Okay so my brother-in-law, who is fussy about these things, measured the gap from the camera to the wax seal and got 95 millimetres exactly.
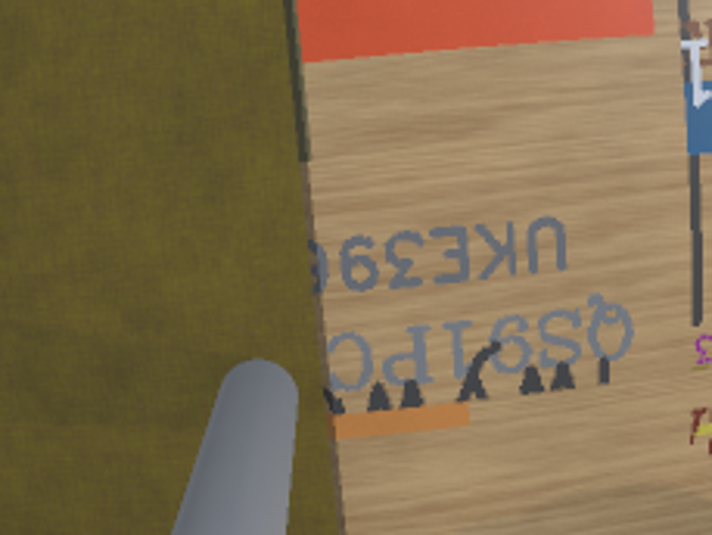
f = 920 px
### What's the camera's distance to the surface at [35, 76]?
approximately 958 millimetres

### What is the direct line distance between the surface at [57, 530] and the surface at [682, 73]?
approximately 1054 millimetres

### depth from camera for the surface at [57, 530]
approximately 1074 millimetres

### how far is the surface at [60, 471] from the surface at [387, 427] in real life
approximately 946 millimetres

